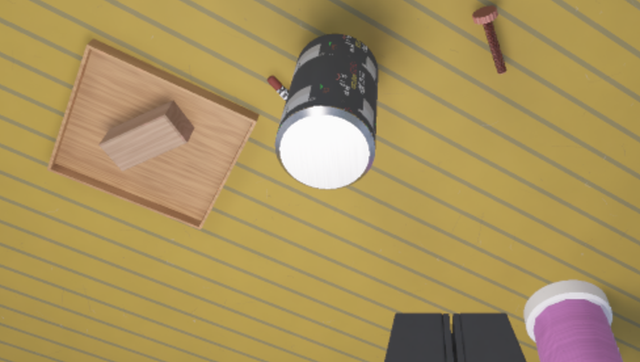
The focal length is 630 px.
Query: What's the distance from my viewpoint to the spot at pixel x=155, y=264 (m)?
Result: Somewhere near 0.664 meters.
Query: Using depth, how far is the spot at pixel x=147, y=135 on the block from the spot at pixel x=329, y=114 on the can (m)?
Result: Around 0.198 meters.
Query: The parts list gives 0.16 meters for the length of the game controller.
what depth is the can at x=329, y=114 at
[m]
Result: Roughly 0.399 meters from the viewpoint.
